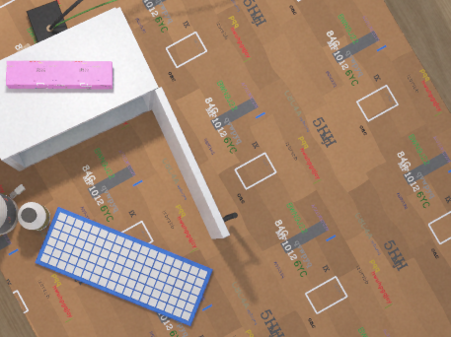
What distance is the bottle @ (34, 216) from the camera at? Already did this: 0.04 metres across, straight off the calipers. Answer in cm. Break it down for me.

Actual size = 4.0 cm (from the question)
Opposite edges: (34, 202), (34, 230)
Apparent size = 230 - 202 = 28 px
Focal length ≈ 760 px
Depth = focal length · actual size / apparent size = 760 · 4.0 / 28 = 108.6 cm
